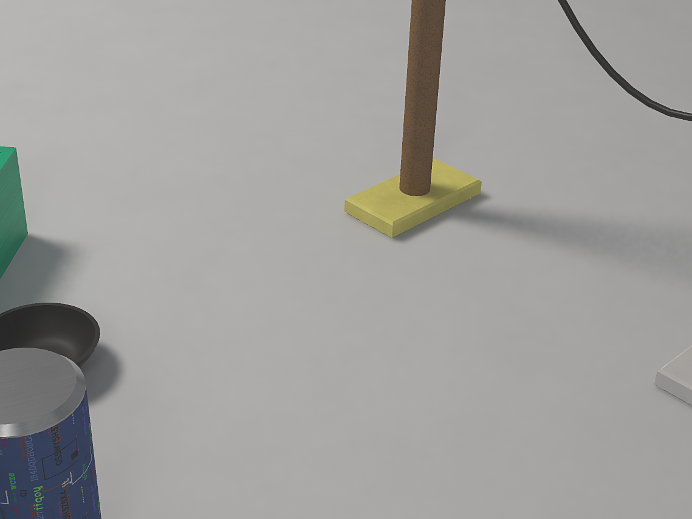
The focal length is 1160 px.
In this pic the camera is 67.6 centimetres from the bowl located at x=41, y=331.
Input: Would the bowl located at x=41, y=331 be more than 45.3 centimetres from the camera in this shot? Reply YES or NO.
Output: YES
